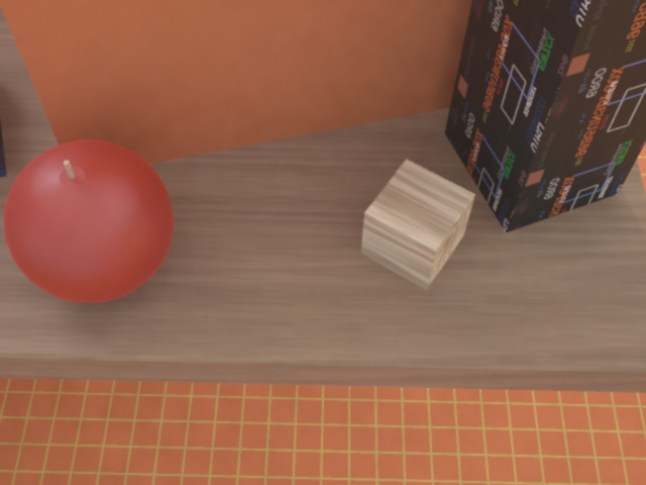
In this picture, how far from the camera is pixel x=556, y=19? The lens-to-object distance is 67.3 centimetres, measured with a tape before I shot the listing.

67.3 centimetres

